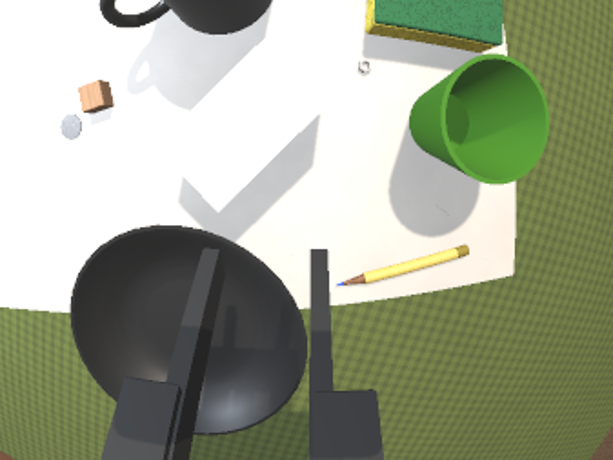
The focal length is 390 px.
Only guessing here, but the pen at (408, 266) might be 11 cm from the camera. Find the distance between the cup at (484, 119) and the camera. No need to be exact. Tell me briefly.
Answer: The cup at (484, 119) is at a depth of 27 cm.
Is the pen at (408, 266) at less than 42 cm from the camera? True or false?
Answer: True.
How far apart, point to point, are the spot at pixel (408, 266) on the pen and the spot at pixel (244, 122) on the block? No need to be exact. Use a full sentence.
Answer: The vector from the spot at pixel (408, 266) on the pen to the spot at pixel (244, 122) on the block has a length of 18 cm.
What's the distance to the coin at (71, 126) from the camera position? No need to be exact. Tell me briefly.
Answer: The scene depth at the coin at (71, 126) is 27 cm.
